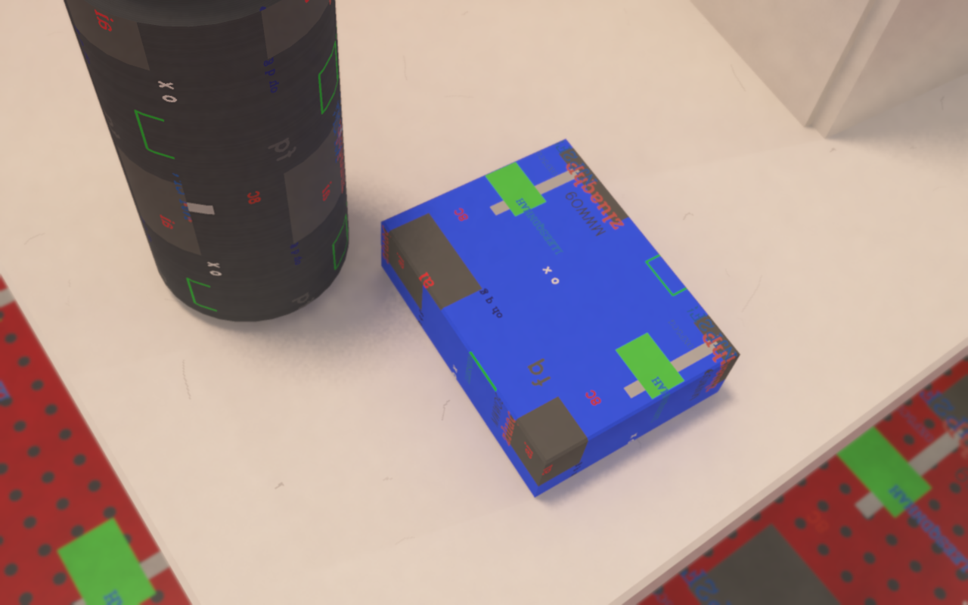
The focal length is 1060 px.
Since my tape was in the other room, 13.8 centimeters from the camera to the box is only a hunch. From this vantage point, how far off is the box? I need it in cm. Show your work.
True size ≈ 7.2 cm
Opposite edges: (451, 371), (648, 241)
Size in pixels = sqrt((648 - 451)^2 + (371 - 241)^2) = 236 px
Depth = focal length * true size / size in pixels = 1060 * 7.2 / 236 = 32.3 cm
